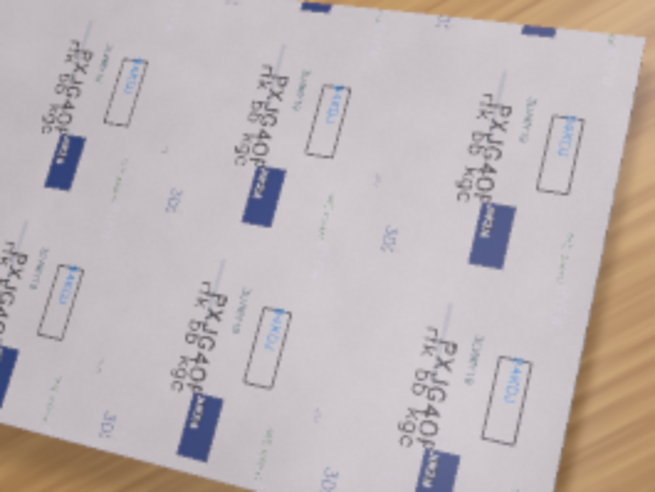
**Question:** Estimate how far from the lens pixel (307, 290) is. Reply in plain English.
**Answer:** About 20.5 cm from the camera.

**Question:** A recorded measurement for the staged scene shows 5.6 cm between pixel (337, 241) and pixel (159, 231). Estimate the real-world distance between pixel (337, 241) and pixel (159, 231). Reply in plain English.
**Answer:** It's 5.6 cm, as stated.

